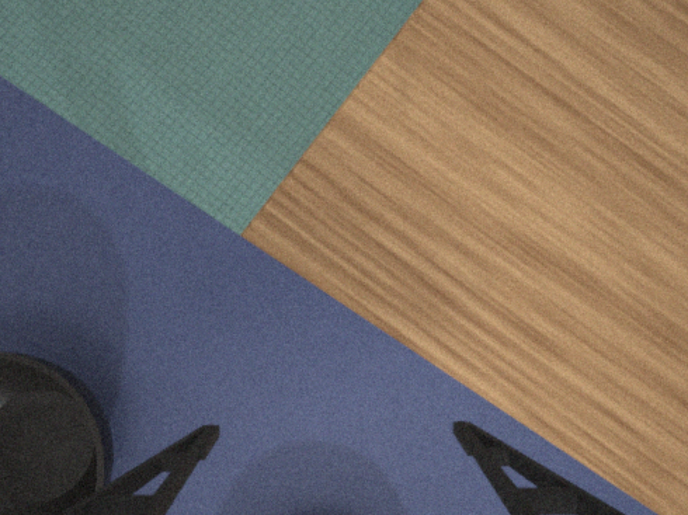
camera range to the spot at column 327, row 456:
24 centimeters.
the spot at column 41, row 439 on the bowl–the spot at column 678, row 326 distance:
37 centimeters.
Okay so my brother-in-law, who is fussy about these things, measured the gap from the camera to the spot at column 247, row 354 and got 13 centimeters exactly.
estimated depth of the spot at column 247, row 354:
13 centimeters.
